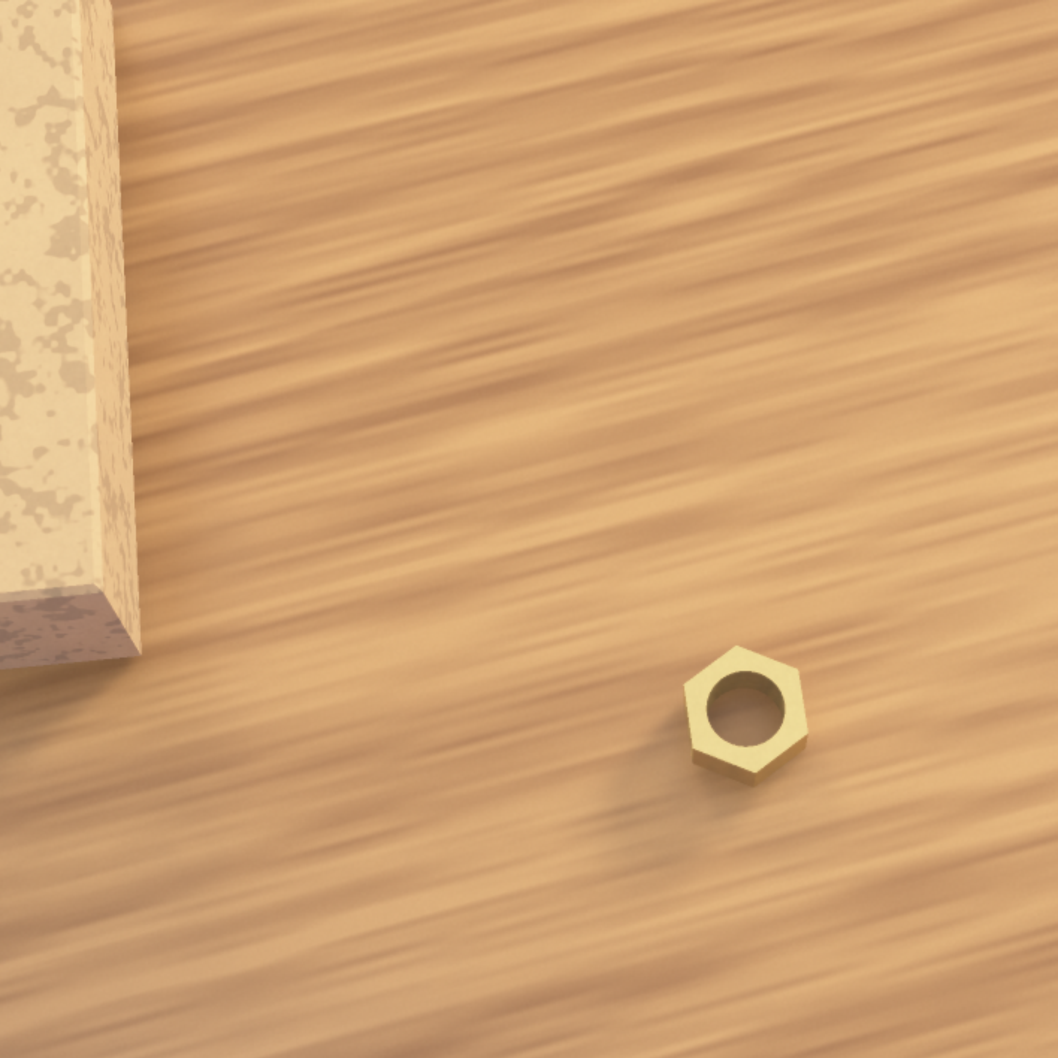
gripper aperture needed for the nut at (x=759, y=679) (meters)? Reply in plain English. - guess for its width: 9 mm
roughly 0.013 m
